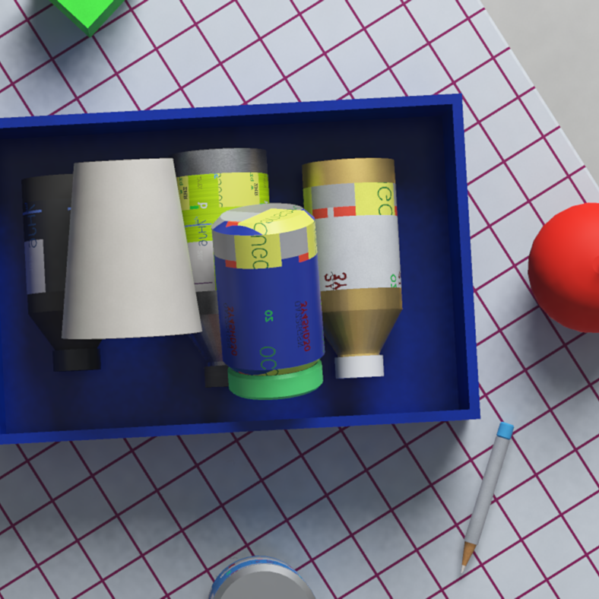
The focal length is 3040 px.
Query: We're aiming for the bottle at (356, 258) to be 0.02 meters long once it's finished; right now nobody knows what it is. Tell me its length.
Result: Around 0.14 meters long.
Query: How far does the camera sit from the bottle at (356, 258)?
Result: Roughly 1.87 meters from the viewpoint.
